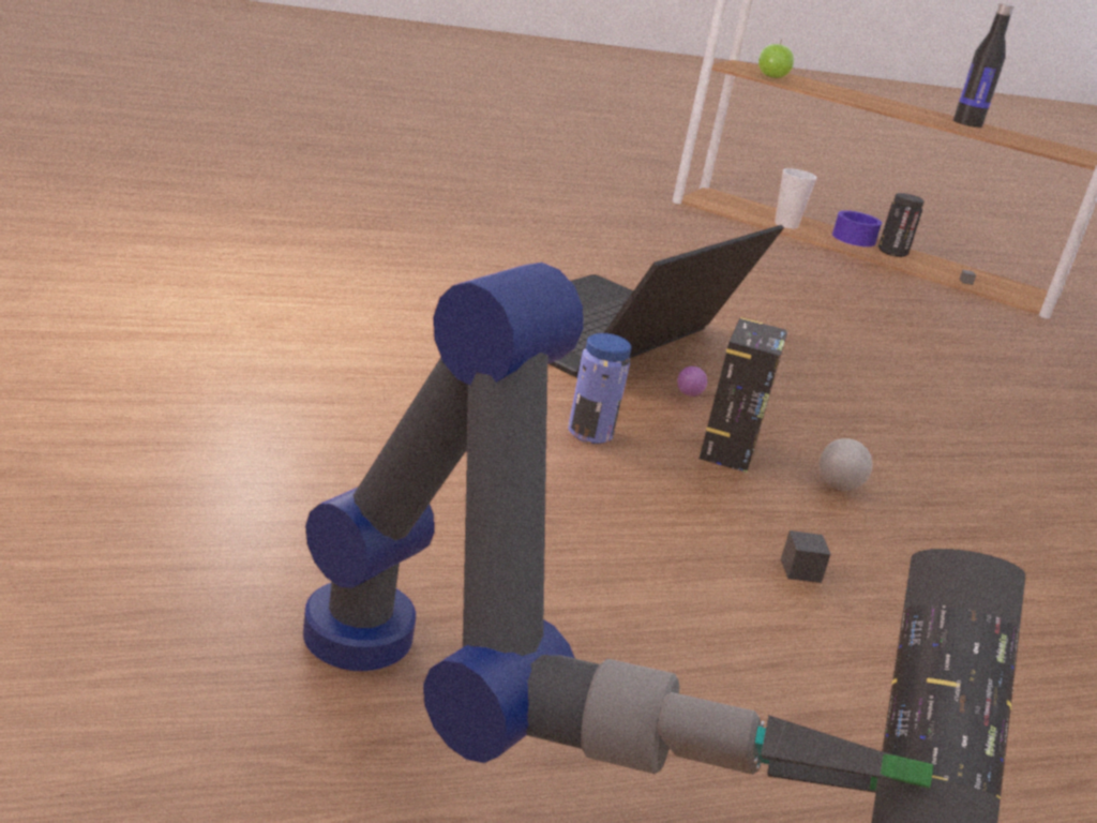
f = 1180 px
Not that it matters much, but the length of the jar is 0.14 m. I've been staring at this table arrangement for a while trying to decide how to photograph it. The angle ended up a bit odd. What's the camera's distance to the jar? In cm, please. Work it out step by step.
Actual span = 14.0 cm (your figure)
Edge pixels: (589, 443), (610, 335)
Apparent span = √((610 - 589)² + (443 - 335)²) = 110 px
Distance = focal length · actual span / apparent span = 1180 · 14.0 / 110 = 150.2 cm
